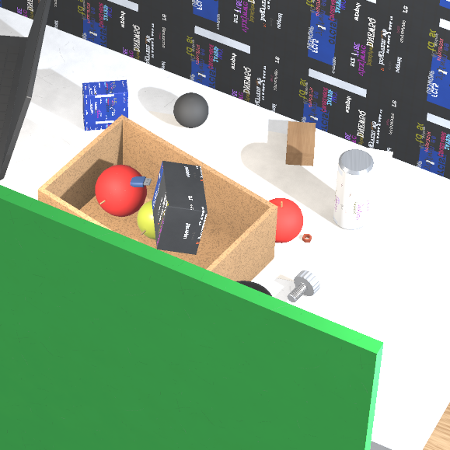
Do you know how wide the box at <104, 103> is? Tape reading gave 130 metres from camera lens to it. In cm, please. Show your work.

130 metres can't be right, so I'll go by the picture.
Distance ≈ 385.9 cm
Edges: (83, 106), (127, 104)
Size in pixels = √((127 - 83)² + (106 - 104)²) = 44 px
Focal length ≈ 2430 px
Actual size = distance · size in pixels / focal length = 385.9 · 44 / 2430 = 7.0 cm
